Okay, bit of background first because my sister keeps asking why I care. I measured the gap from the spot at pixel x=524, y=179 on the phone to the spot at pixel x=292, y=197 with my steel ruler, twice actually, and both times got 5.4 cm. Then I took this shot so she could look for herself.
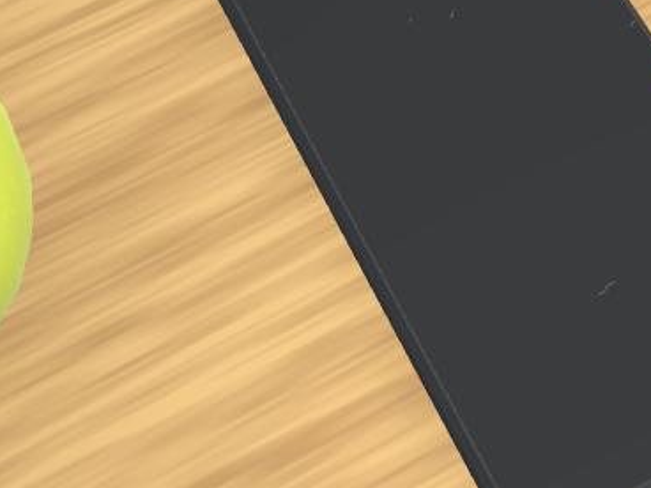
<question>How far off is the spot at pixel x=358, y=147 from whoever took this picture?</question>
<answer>It's 39.5 cm away.</answer>
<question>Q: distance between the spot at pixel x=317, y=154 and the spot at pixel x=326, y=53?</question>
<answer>Straight line: 2.8 cm.</answer>
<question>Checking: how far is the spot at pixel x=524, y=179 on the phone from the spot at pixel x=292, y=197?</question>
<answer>5.4 cm</answer>
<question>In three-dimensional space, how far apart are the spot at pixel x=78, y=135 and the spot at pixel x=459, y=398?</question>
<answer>Straight line: 11.5 cm.</answer>
